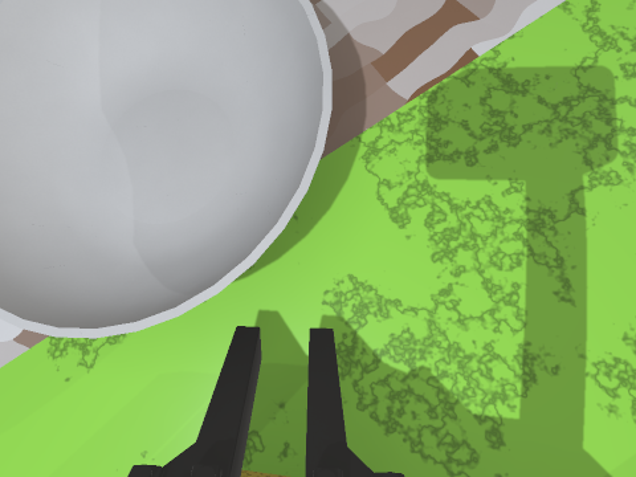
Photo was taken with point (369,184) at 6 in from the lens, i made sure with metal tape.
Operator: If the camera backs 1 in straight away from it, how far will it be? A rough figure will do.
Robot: That comes to 7 in.
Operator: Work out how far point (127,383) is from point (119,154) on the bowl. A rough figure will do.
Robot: 4 in
